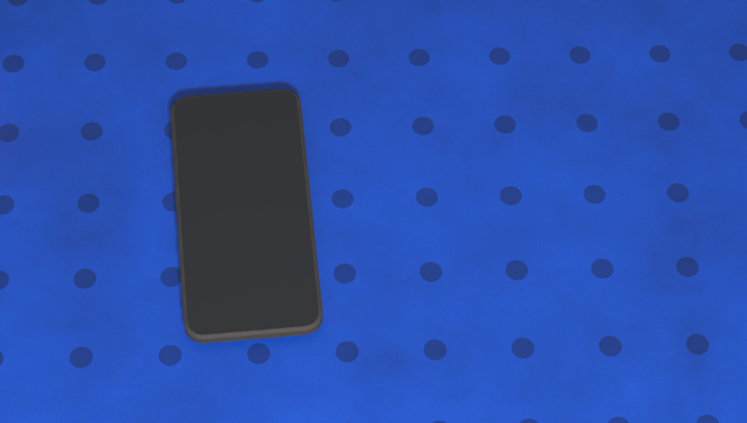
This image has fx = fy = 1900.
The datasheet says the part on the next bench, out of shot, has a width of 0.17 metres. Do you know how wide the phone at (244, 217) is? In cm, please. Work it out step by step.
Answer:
Distance ≈ 99.0 cm
Opposite edges: (177, 221), (311, 211)
Apparent span = √((311 - 177)² + (221 - 211)²) = 134 px
Actual span = distance · apparent span / focal length = 99.0 · 134 / 1900 = 7.0 cm
